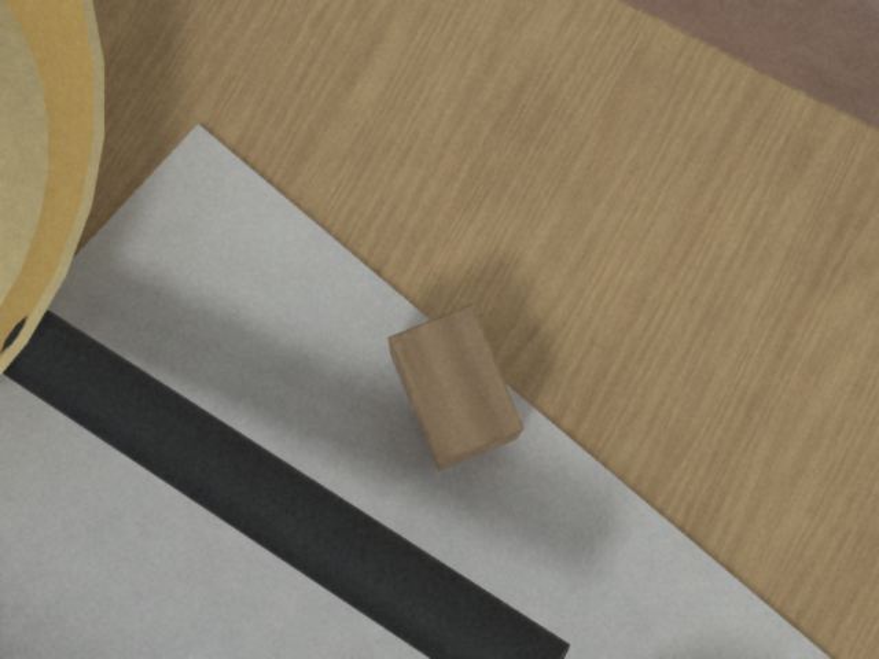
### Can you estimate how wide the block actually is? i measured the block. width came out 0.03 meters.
For the block, the width is 0.03 meters.

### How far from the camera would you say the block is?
The distance from the camera to the block is 0.44 meters.

